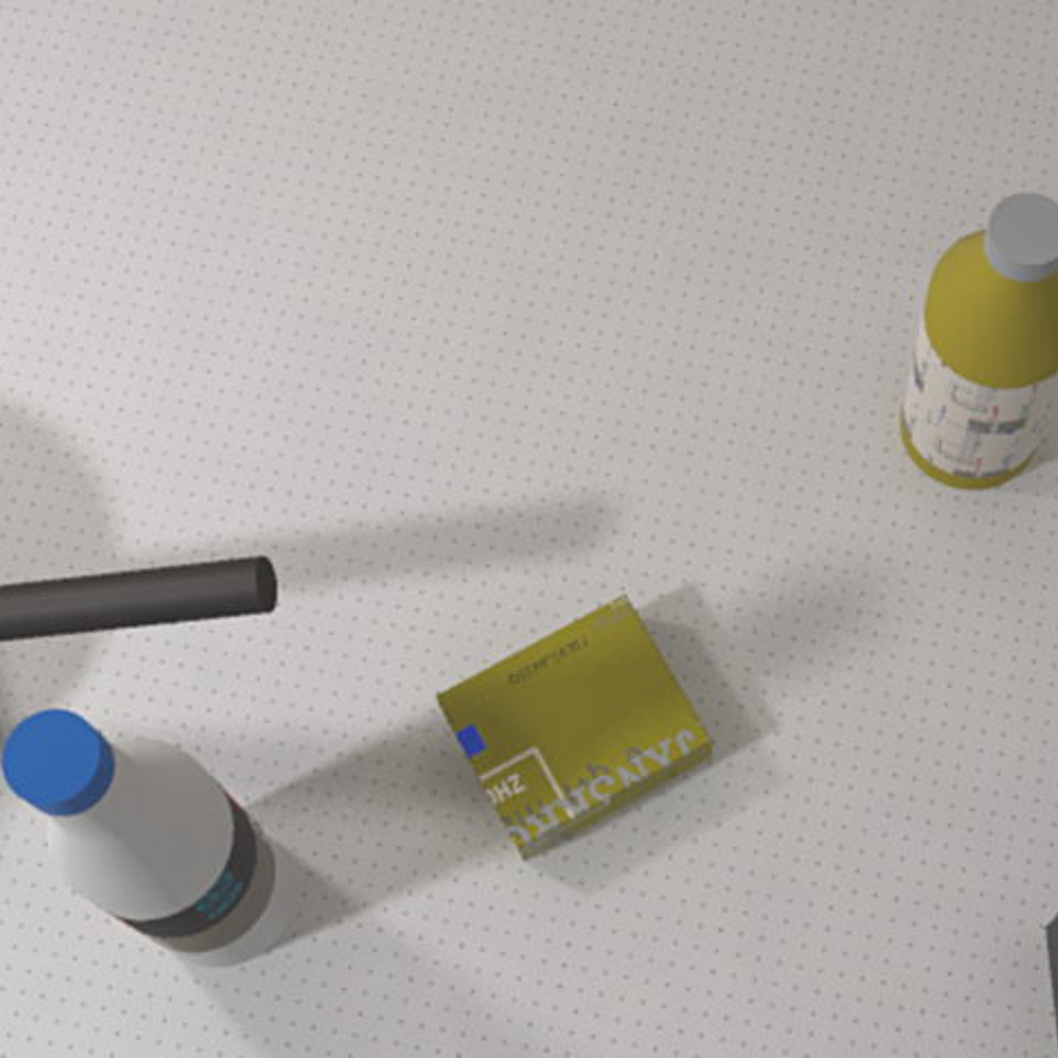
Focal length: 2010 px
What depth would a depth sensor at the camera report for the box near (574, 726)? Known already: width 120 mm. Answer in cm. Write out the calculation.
True size = 12.0 cm (as stated)
Edge pixels: (480, 778), (670, 672)
Size in pixels = sqrt((670 - 480)**2 + (778 - 672)**2) = 218 px
Distance = focal length * true size / size in pixels = 2010 * 12.0 / 218 = 110.6 cm
